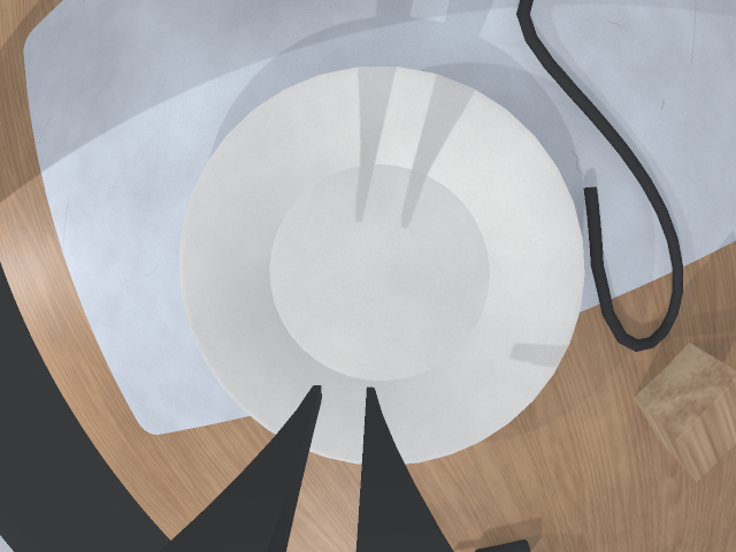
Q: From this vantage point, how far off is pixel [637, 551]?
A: 7.4 inches.
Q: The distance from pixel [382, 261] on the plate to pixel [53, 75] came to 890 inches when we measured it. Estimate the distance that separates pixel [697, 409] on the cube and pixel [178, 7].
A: 12.2 inches.
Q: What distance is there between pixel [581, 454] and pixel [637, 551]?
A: 5.4 inches.
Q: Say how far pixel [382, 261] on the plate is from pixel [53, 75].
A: Roughly 8.8 inches. The 890 inches figure must have the wrong number or unit.
